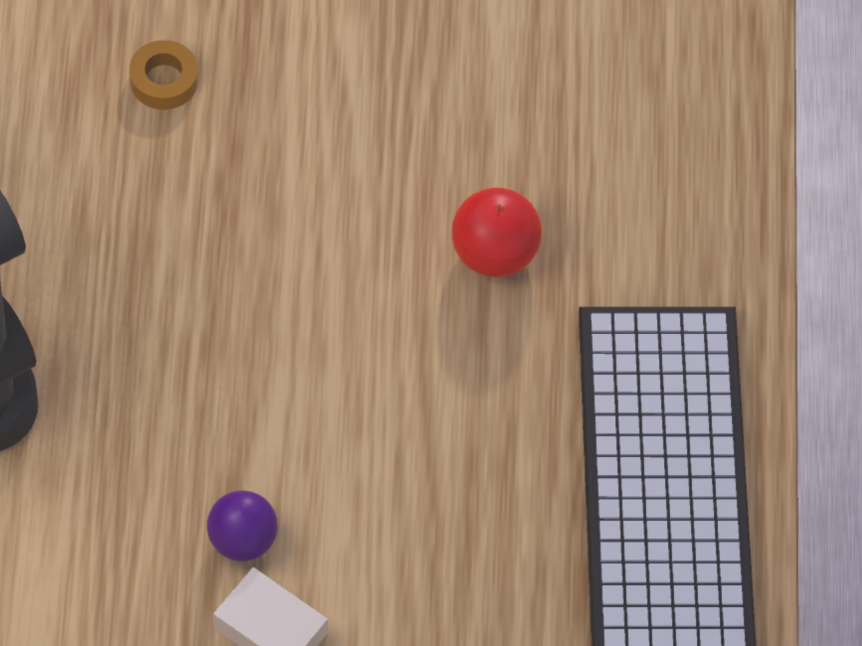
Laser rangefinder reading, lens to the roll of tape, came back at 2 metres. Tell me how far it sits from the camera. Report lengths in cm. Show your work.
Depth ≈ 200.0 cm (as stated)
There's nothing to calculate: the depth is 200.0 cm.
